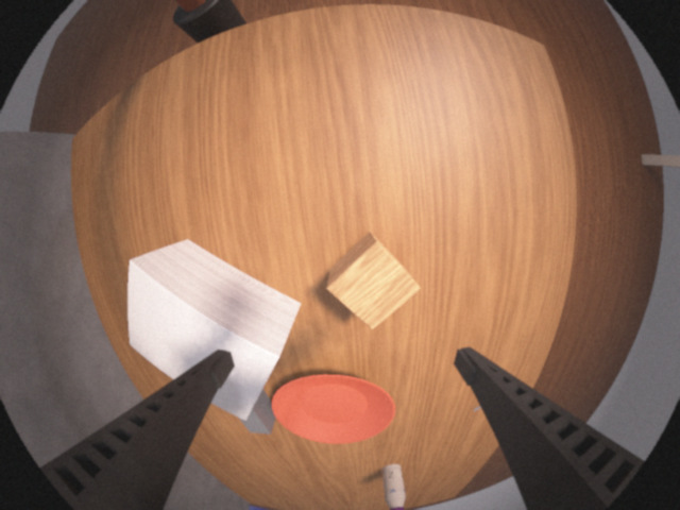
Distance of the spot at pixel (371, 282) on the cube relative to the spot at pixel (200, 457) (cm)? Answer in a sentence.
Measured in 3D, the distance from the spot at pixel (371, 282) on the cube to the spot at pixel (200, 457) is 77.8 cm.
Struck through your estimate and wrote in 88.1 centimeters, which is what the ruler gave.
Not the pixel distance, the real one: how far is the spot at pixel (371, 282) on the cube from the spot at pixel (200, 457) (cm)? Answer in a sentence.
A straight line from the spot at pixel (371, 282) on the cube to the spot at pixel (200, 457) would be 88.1 cm long.
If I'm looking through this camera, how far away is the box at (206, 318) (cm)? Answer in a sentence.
Relative to the camera, the box at (206, 318) sits at a depth of 17.4 cm.
